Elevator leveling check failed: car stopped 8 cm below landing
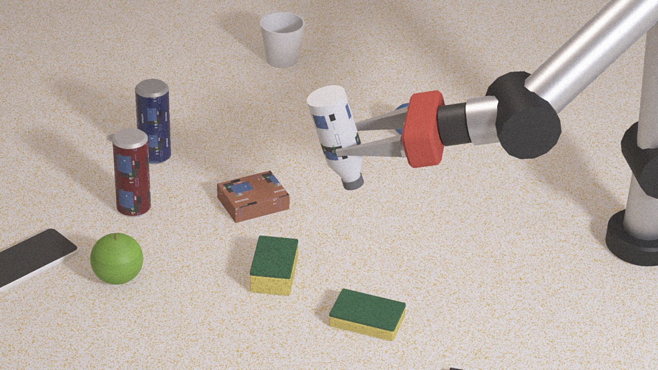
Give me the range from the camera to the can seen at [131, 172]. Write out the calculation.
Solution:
True size ≈ 5.2 cm
Opposite edges: (114, 173), (149, 171)
Size in pixels = √((149 - 114)² + (173 - 171)²) = 35 px
Focal length ≈ 1530 px
Distance = focal length × true size / size in pixels = 1530 × 5.2 / 35 = 227.3 cm
